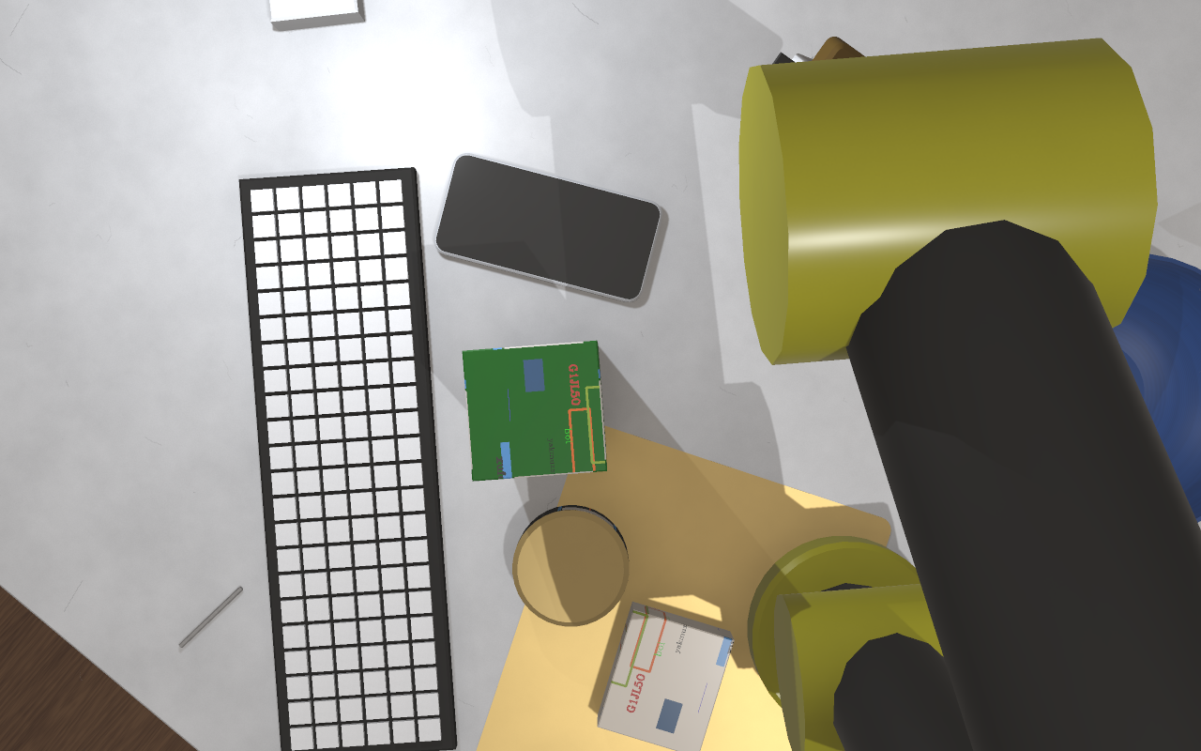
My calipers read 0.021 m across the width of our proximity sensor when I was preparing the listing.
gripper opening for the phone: 0.077 m
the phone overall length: 0.159 m
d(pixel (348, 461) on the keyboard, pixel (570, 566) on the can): 0.182 m
